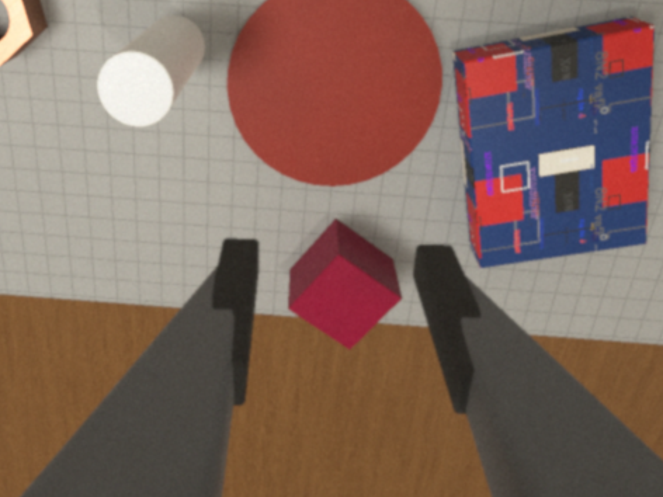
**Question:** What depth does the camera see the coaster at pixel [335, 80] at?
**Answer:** roughly 30.4 centimetres

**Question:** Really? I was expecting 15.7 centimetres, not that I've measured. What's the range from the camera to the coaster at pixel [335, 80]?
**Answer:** roughly 30.4 centimetres

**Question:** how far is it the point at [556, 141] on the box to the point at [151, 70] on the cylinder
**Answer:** roughly 18.2 centimetres

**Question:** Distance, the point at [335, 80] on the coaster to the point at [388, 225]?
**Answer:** roughly 8.3 centimetres

